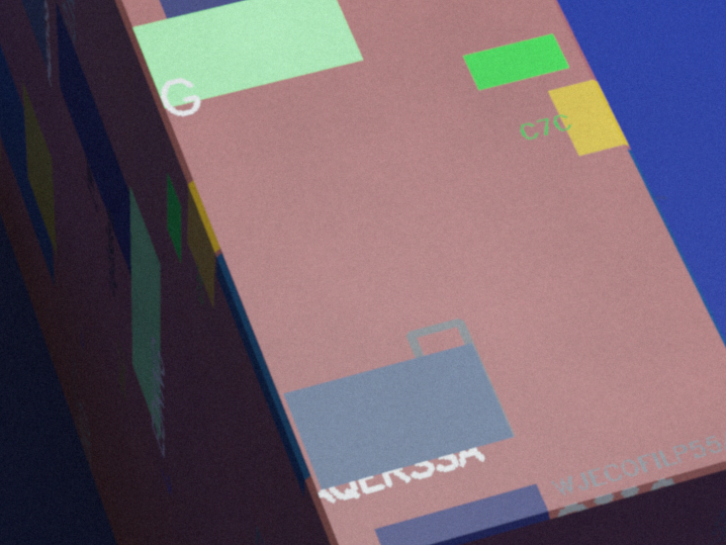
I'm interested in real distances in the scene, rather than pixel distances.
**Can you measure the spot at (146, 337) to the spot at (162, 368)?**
roughly 0.009 metres

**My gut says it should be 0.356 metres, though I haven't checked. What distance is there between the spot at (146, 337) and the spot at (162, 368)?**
roughly 0.009 metres

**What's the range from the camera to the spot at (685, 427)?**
roughly 0.432 metres

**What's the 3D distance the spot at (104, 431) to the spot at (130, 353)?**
roughly 0.055 metres

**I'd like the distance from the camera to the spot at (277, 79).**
roughly 0.463 metres

